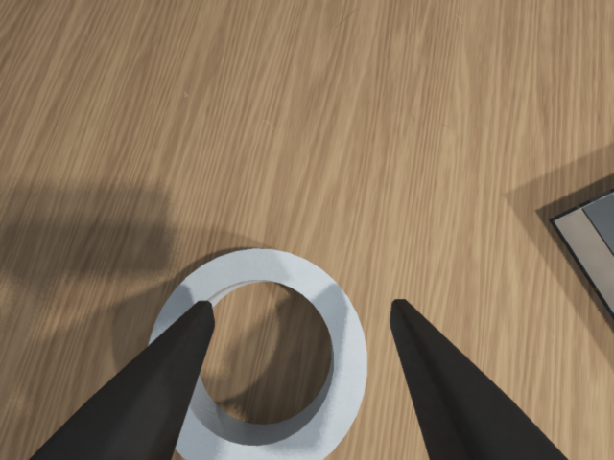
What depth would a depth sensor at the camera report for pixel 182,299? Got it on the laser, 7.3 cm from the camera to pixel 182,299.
I'll go with the given 7.3 cm.

